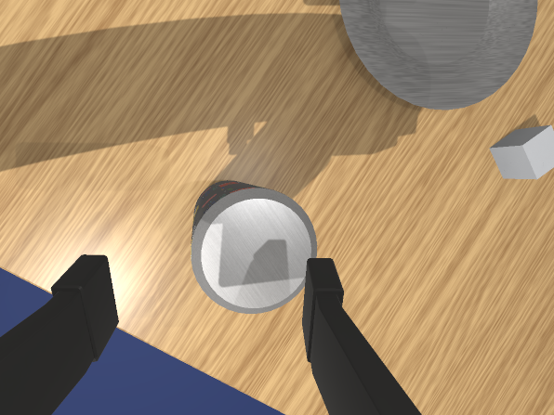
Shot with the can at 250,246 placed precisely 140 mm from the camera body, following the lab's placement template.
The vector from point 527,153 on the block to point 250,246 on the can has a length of 276 mm.
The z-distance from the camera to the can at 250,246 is 140 mm.
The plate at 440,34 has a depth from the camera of 295 mm.
